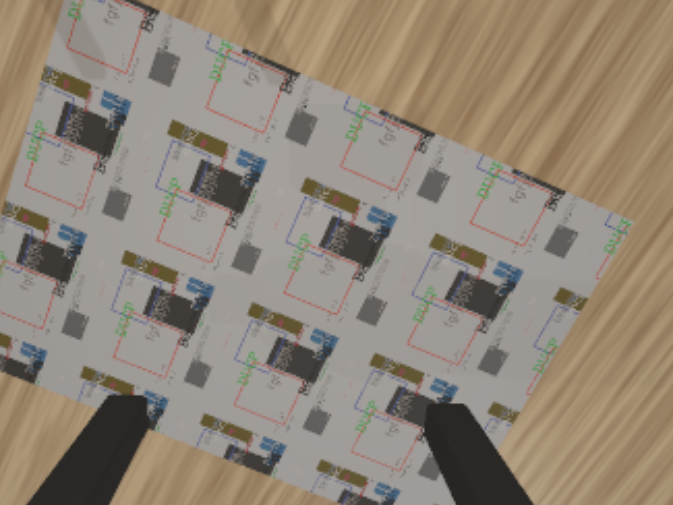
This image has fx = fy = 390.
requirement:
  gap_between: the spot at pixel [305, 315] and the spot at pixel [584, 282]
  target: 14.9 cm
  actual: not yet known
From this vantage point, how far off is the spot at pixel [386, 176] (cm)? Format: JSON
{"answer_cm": 19.9}
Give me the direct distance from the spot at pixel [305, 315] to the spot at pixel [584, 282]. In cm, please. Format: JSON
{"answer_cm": 14.5}
